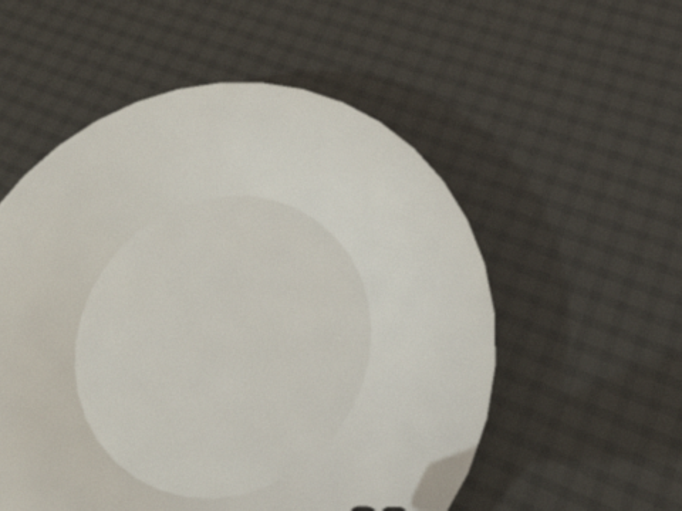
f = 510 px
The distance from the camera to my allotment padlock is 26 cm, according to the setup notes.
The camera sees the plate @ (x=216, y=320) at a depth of 19 cm.
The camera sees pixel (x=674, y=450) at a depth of 16 cm.
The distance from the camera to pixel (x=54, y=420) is 19 cm.
